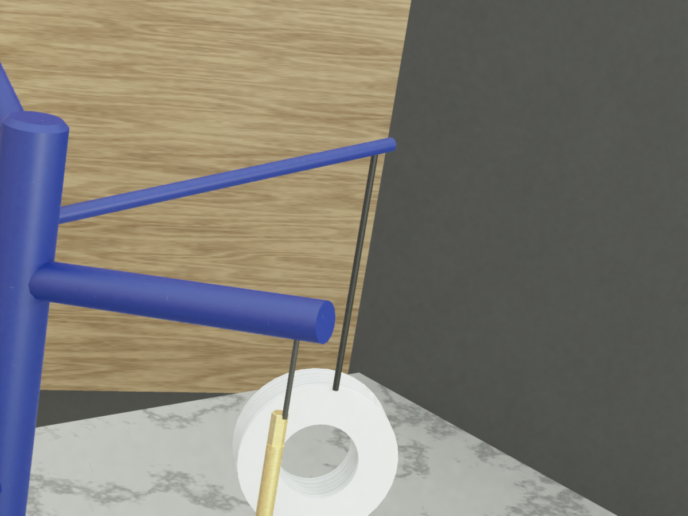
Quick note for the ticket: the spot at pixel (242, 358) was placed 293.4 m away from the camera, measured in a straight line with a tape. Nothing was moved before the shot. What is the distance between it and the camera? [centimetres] I think there's been a mix-up: it looks like 293.4 centimeters, not 293.4 m.
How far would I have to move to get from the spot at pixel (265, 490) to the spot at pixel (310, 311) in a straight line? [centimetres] 5.9 centimeters.
